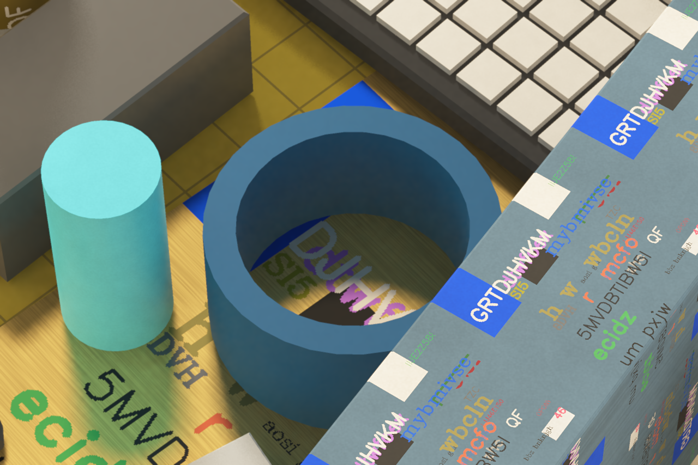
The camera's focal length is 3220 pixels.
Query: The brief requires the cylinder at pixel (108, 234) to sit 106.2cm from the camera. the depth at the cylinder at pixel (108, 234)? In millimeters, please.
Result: 1016 millimeters
